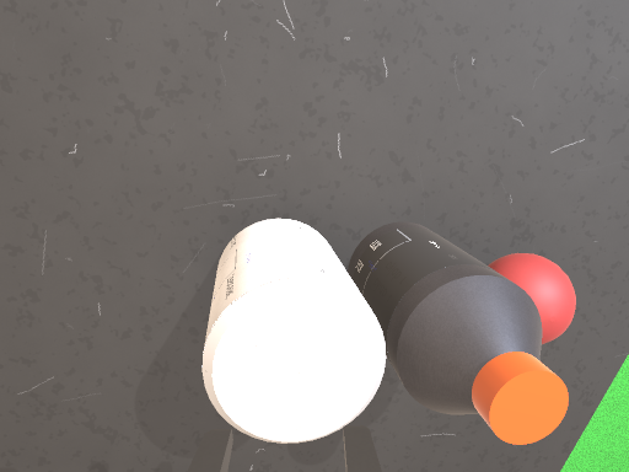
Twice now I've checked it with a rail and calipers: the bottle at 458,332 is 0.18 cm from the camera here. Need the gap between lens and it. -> Roughly 0.18 m. The 0.18 cm figure must have the wrong number or unit.
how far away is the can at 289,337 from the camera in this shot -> 0.175 m
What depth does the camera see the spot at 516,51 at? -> 0.27 m
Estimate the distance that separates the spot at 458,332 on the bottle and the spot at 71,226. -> 0.214 m
